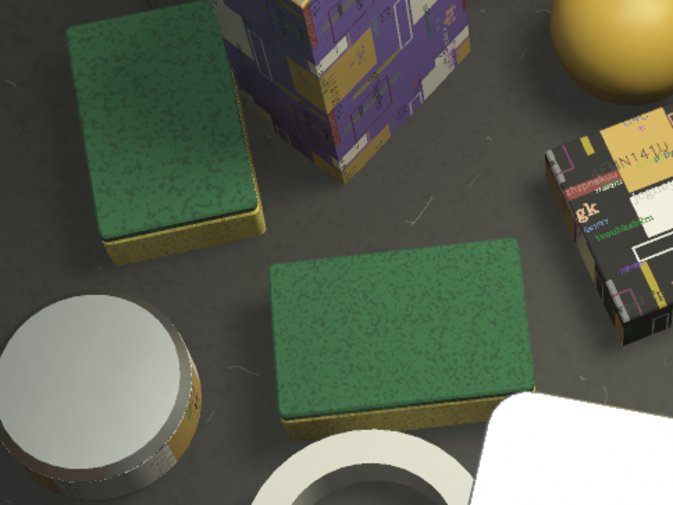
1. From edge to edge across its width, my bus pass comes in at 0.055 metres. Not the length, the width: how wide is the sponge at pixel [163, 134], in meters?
around 0.069 metres
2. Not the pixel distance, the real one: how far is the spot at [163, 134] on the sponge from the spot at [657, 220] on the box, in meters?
around 0.218 metres
